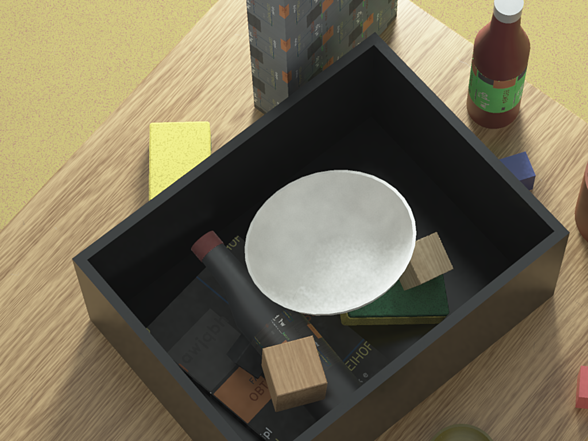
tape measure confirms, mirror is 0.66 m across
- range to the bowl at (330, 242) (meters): 2.17
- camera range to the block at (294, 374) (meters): 2.04
